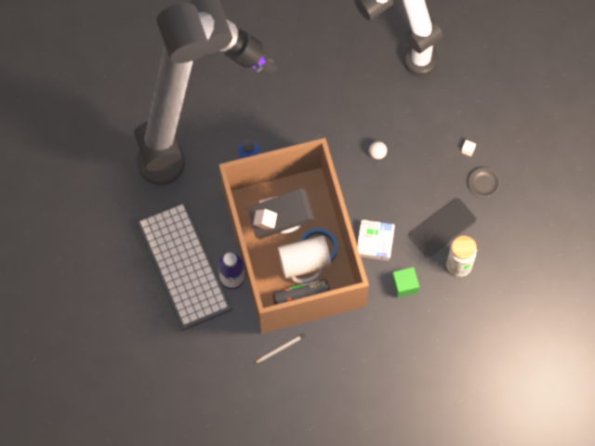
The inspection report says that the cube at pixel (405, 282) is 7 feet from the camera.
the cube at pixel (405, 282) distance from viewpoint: 7 feet
